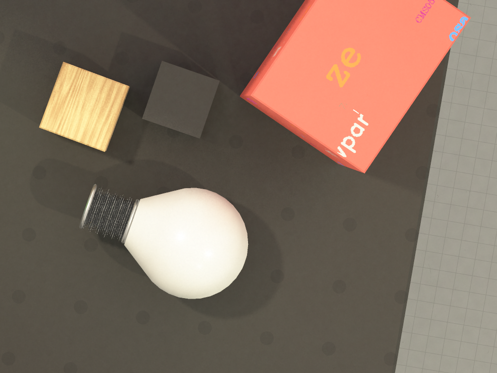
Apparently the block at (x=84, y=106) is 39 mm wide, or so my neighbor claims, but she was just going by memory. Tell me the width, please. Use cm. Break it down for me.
Depth ~ 127.1 cm
Edge pixels: (51, 94), (117, 119)
Size in pixels = sqrt((117 - 51)**2 + (119 - 94)**2) = 71 px
Focal length ~ 2390 px
True size = depth * size in pixels / focal length = 127.1 * 71 / 2390 = 3.8 cm
